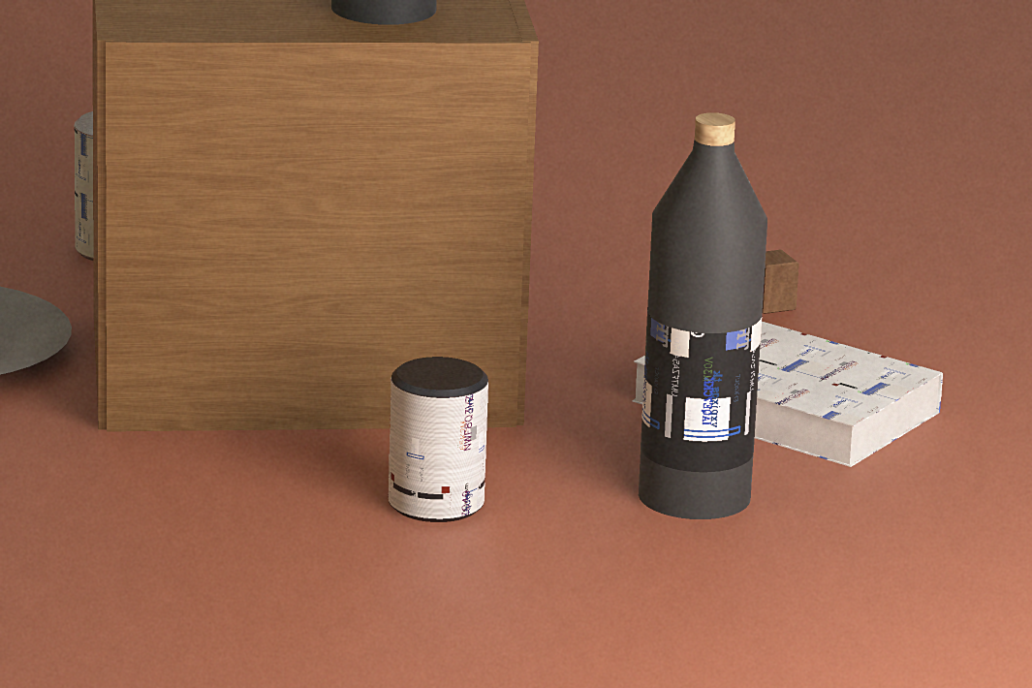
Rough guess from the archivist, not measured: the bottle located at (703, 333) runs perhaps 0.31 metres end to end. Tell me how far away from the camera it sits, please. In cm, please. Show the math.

Actual span: about 31.9 cm
Edge pixels: (694, 519), (715, 112)
Apparent span = sqrt((715 - 694)^2 + (519 - 112)^2) = 408 px
Focal length: about 4310 px
Depth = focal length * actual span / apparent span = 4310 * 31.9 / 408 = 337.0 cm
